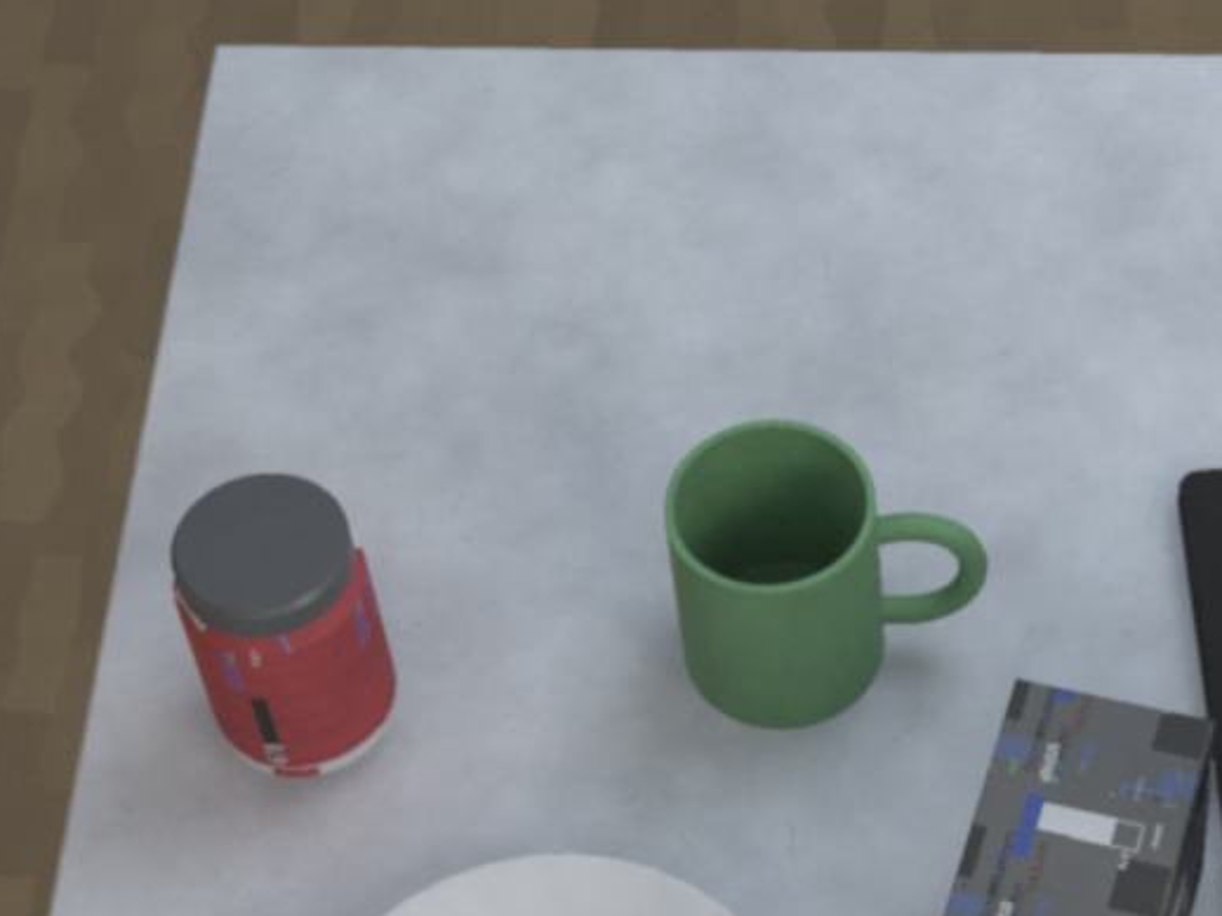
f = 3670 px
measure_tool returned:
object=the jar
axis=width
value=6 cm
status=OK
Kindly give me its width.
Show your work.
Physical span = 6.0 cm (your figure)
So the width is 6.0 cm.
